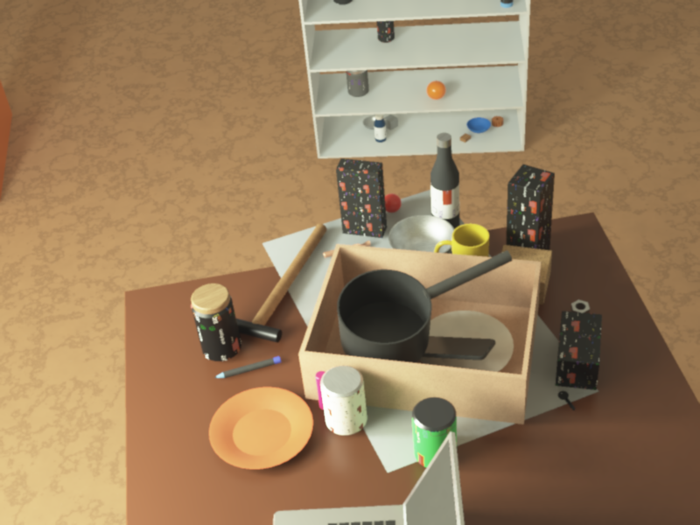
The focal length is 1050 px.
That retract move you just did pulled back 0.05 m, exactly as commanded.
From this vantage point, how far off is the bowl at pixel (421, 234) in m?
2.24 m.
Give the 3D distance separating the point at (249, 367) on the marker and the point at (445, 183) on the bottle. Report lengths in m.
0.56 m.
